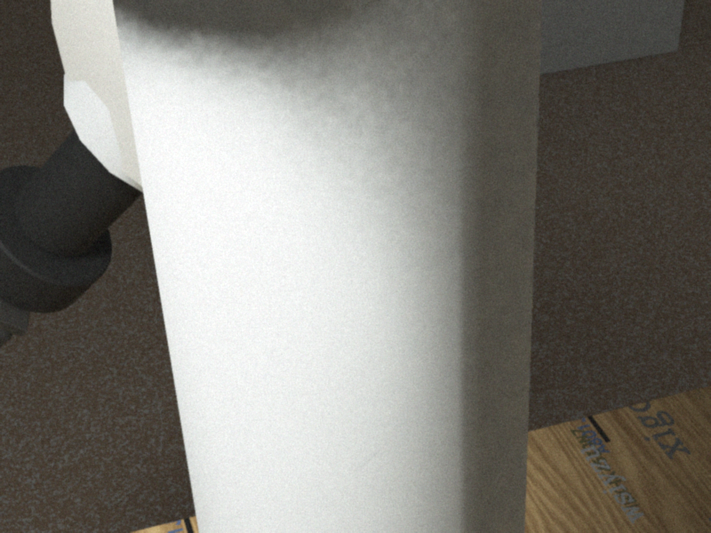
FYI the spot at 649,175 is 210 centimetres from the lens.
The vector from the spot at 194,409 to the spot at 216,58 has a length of 7.2 centimetres.
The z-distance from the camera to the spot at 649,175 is 210 centimetres.
